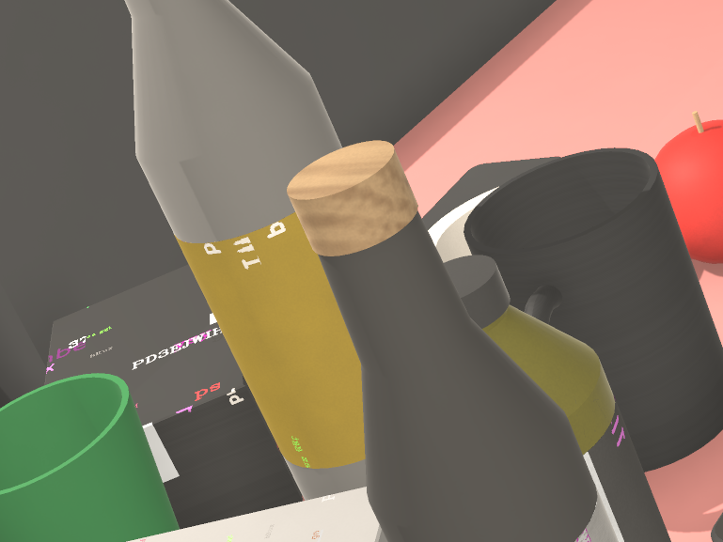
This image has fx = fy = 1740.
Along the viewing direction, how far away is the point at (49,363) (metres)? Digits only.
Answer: 0.855
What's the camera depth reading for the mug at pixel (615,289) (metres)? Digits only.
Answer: 0.662
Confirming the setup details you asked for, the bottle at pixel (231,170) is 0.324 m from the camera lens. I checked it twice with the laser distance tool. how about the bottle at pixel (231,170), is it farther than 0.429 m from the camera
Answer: Nope.
